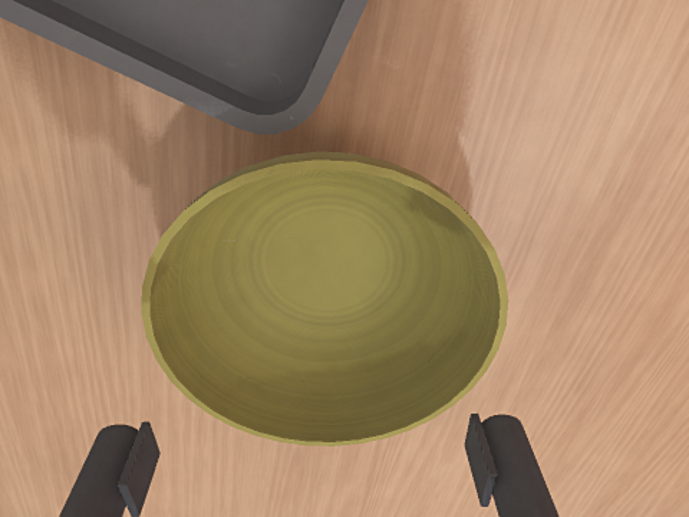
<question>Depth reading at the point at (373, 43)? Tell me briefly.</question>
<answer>Depth: 17.9 cm.</answer>
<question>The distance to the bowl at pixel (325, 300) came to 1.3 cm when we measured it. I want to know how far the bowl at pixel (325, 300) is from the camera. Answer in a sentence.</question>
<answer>I think there's been a mix-up: it looks like 23.7 cm, not 1.3 cm.</answer>
